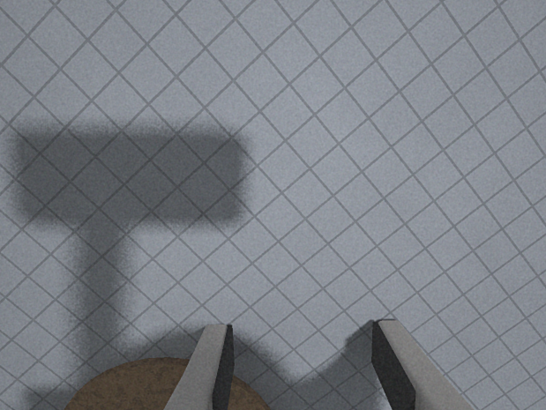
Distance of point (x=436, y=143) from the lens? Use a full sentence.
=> In camera coordinates, point (x=436, y=143) has a depth of 4.9 inches.
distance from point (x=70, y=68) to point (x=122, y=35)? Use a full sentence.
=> The vector from point (x=70, y=68) to point (x=122, y=35) has a length of 0.8 inches.
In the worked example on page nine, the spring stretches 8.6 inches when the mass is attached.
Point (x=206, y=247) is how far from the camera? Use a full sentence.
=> In camera coordinates, point (x=206, y=247) has a depth of 5.2 inches.
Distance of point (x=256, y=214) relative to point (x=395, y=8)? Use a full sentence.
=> Measured point to point, point (x=395, y=8) and point (x=256, y=214) are 3.1 inches apart.
